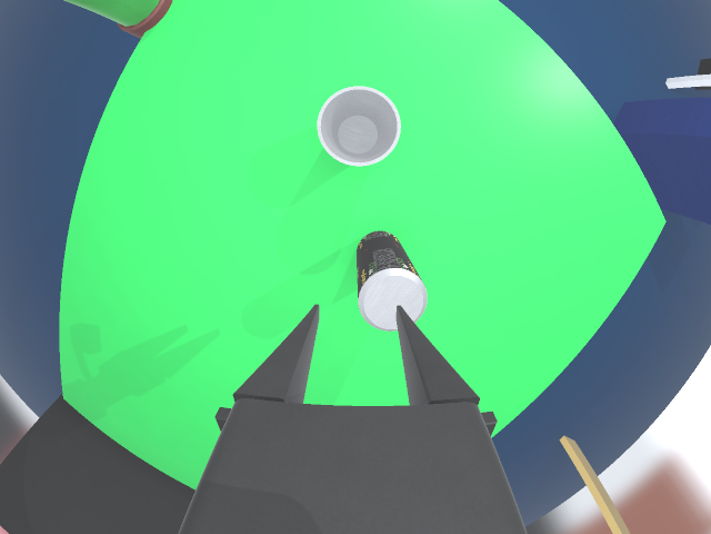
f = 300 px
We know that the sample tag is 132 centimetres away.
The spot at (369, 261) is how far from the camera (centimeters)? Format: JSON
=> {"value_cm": 25}
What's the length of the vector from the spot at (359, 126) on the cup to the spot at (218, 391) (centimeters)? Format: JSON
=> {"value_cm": 43.2}
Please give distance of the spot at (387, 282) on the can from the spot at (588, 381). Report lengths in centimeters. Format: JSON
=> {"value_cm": 238.9}
